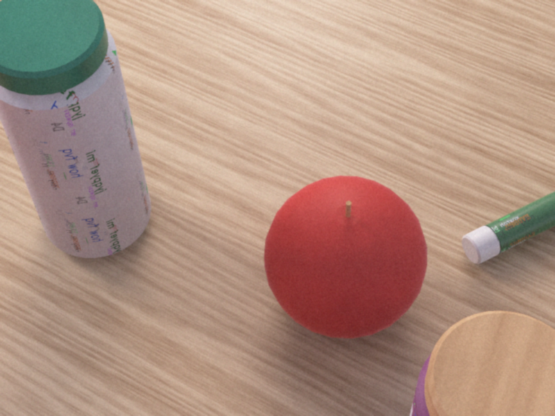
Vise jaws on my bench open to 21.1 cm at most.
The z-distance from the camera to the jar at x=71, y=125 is 44.7 cm.
